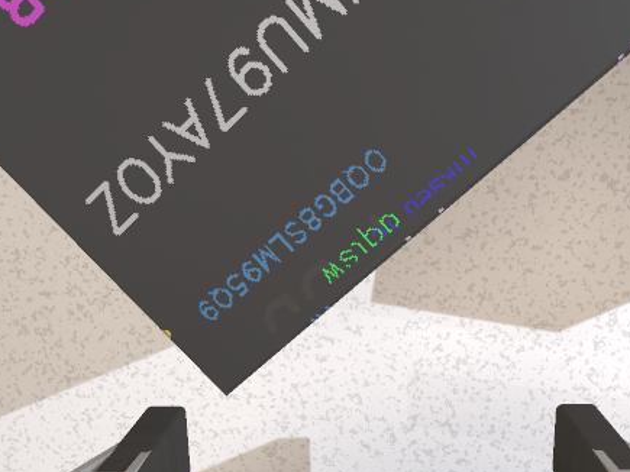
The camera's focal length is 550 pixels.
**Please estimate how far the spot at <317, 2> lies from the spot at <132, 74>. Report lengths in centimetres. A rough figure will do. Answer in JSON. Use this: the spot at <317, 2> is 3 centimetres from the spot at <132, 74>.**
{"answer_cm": 3}

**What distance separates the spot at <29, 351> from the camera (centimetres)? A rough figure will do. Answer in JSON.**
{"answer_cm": 16}

